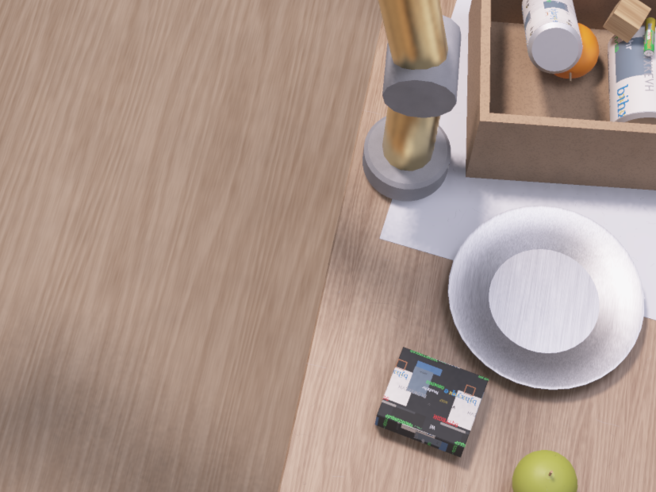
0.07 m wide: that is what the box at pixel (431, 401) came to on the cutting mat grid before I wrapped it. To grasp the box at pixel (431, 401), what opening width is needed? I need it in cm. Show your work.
True size = 7.0 cm (your figure)
There's nothing to calculate: the width is 7.0 cm.
